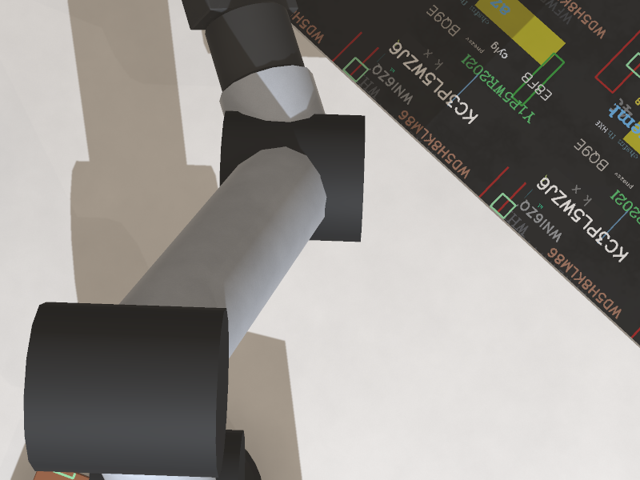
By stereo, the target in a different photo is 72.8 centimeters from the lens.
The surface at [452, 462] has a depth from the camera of 120.2 centimeters.
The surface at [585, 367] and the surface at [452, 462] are 13.1 centimeters apart.
